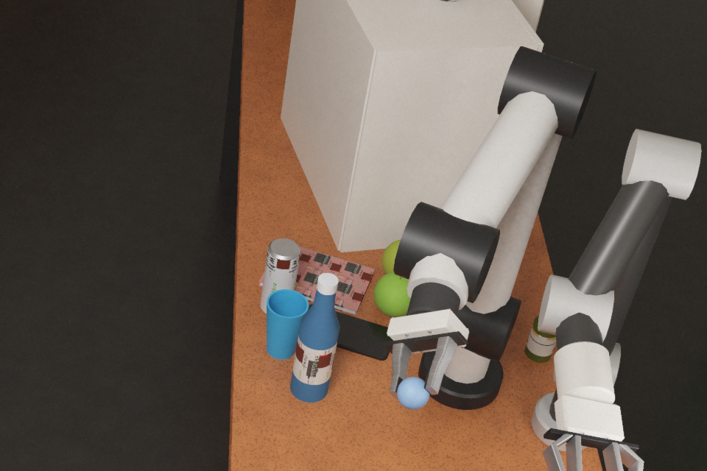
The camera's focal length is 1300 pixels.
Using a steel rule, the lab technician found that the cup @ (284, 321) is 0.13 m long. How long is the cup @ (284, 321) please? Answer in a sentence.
The true length of the cup @ (284, 321), not its pixel size, is 0.13 m.
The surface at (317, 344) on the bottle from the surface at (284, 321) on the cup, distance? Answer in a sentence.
The straight-line distance between the surface at (317, 344) on the bottle and the surface at (284, 321) on the cup is 0.11 m.
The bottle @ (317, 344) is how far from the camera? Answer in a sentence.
The depth of the bottle @ (317, 344) is 2.25 m.
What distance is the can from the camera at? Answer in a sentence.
Seen from the camera, the can lies at a depth of 2.42 m.
